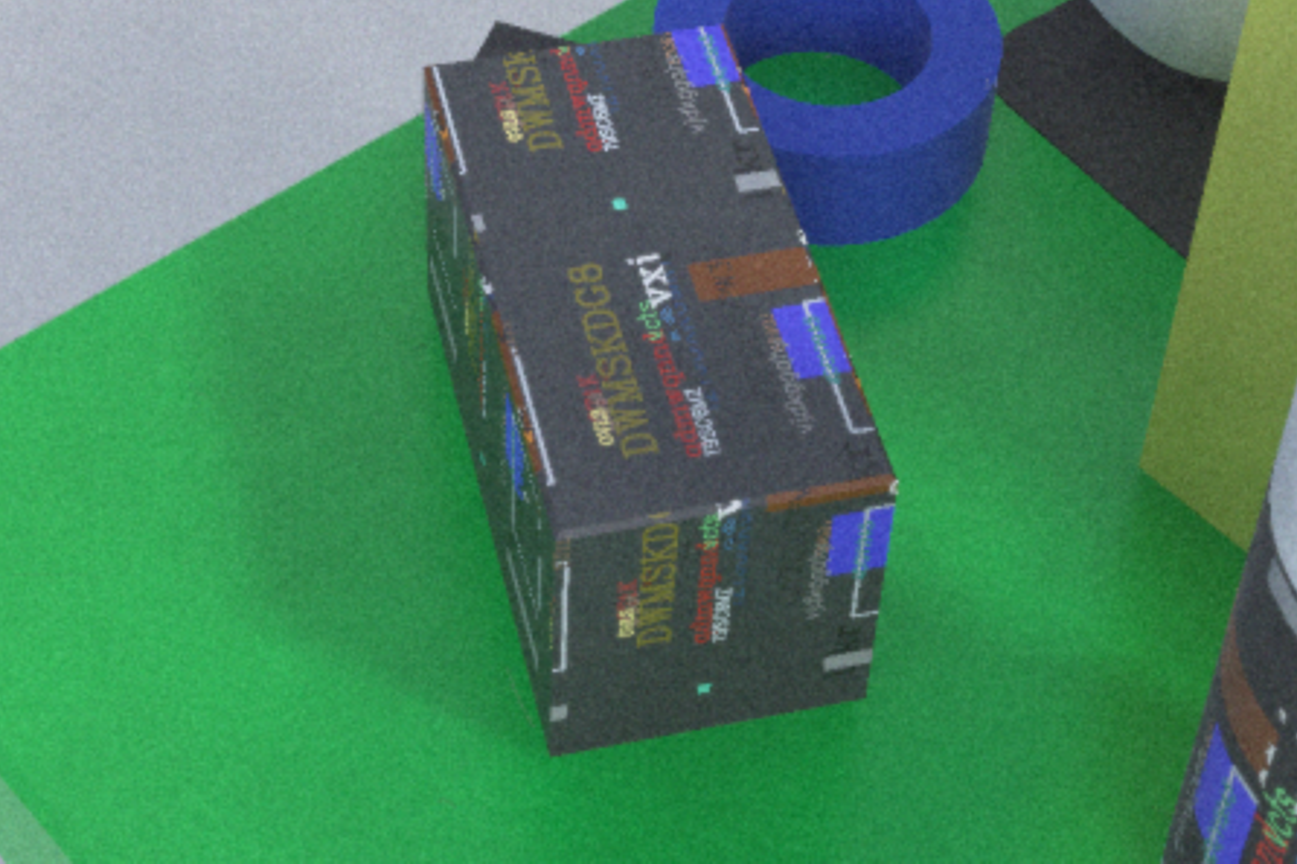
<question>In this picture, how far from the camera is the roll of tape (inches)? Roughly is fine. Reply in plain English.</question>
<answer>Seen from the camera, the roll of tape lies at a depth of 19 inches.</answer>
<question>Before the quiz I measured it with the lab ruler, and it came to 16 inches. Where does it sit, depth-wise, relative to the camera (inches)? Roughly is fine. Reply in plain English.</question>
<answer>The roll of tape has a depth from the camera of 16 inches.</answer>
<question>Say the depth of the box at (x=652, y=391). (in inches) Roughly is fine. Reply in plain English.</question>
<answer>The box at (x=652, y=391) has a depth from the camera of 13 inches.</answer>
